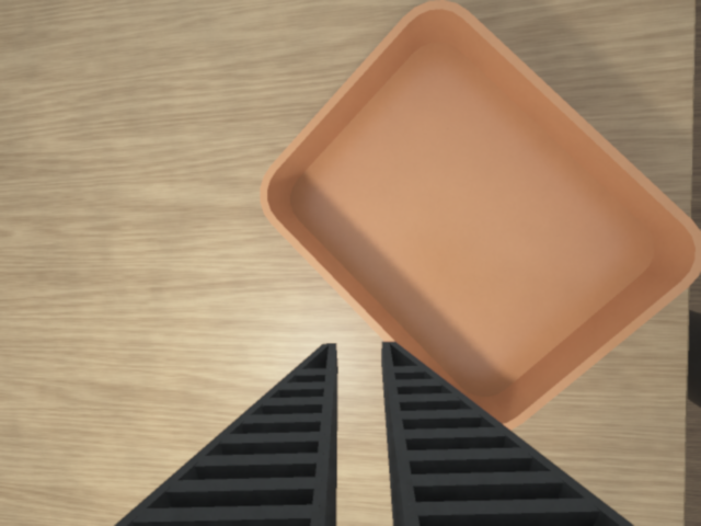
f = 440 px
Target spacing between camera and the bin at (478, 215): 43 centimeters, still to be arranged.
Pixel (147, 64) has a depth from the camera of 44 centimeters.
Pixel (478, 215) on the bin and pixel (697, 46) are 115 centimeters apart.
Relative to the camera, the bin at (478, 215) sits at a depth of 39 centimeters.
